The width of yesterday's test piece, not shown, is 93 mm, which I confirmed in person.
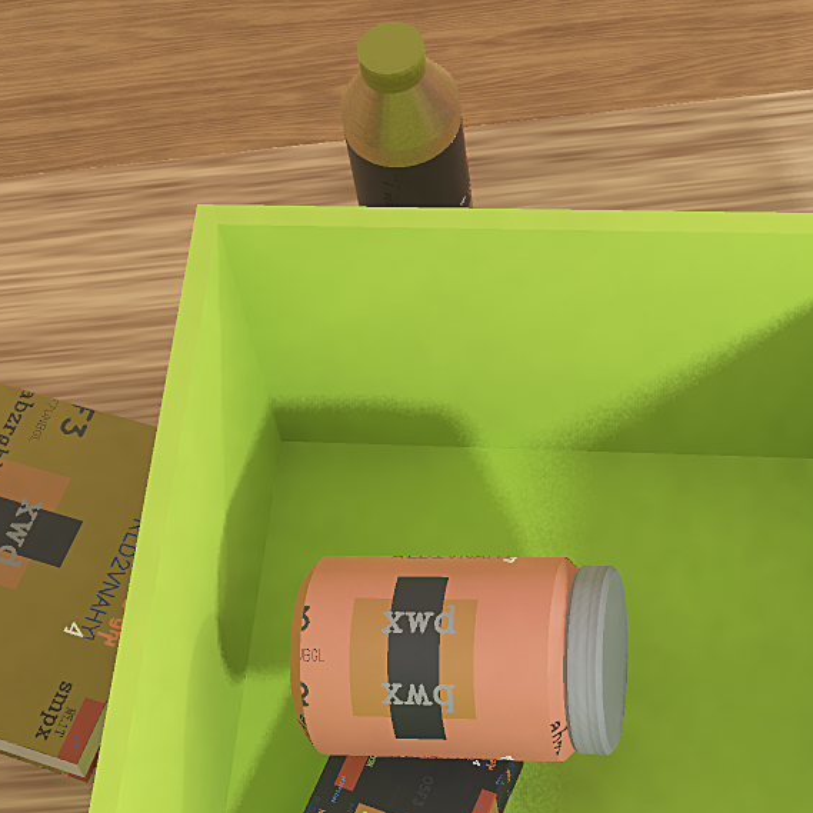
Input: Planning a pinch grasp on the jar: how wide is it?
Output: 80 mm
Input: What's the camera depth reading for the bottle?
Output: 1020 mm
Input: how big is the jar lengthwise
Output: 133 mm
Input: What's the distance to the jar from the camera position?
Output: 870 mm
